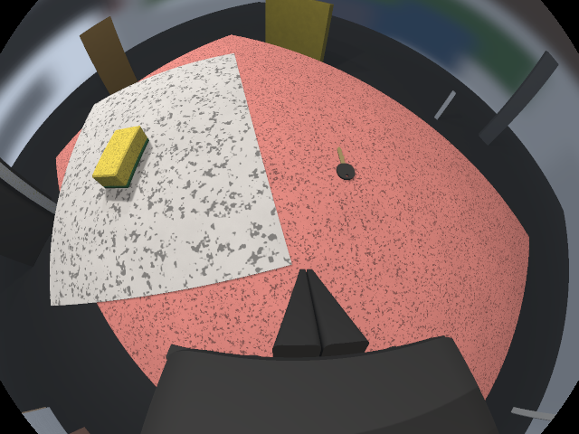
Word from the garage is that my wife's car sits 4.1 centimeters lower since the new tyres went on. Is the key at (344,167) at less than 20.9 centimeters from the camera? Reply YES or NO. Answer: NO.
